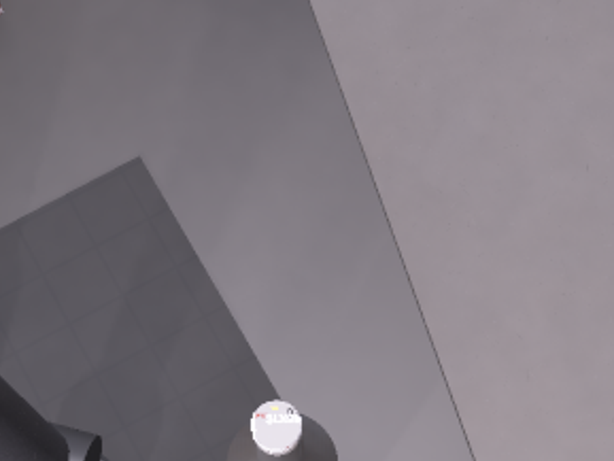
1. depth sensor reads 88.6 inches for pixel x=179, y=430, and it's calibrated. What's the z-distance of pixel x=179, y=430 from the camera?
88.6 inches
